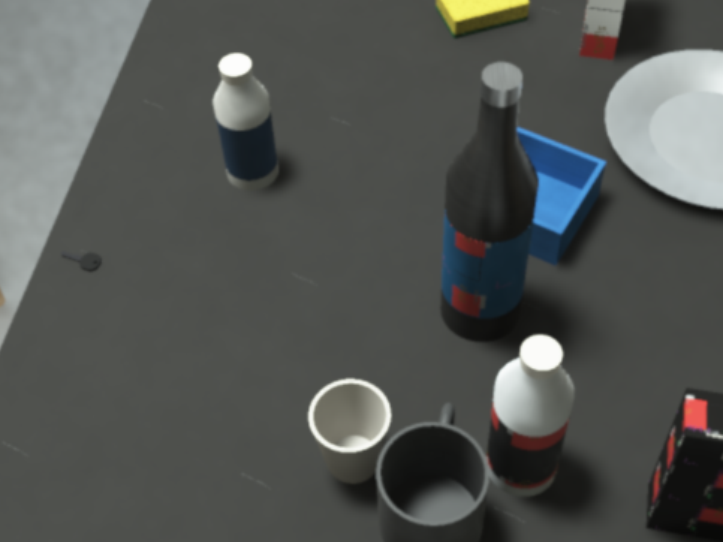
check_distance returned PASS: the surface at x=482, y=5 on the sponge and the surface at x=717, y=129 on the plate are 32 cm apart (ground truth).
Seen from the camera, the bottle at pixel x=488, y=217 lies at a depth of 90.9 cm.
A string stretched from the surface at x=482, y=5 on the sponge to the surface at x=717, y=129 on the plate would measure 32 cm.
